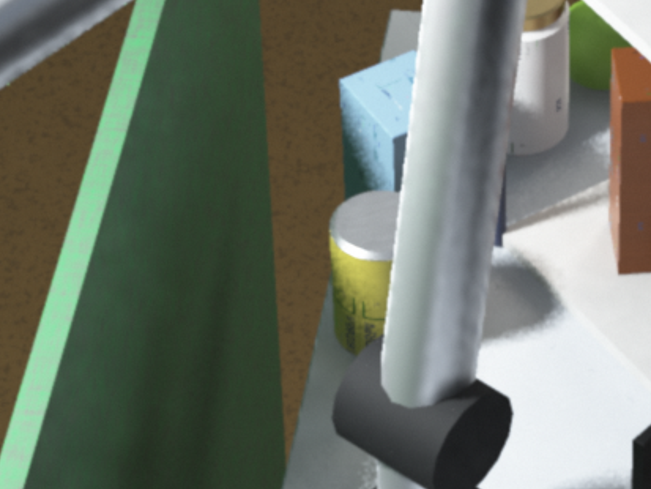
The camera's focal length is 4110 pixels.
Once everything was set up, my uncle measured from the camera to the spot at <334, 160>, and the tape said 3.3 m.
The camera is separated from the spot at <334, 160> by 3.3 m.
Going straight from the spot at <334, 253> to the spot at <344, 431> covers 0.18 m.
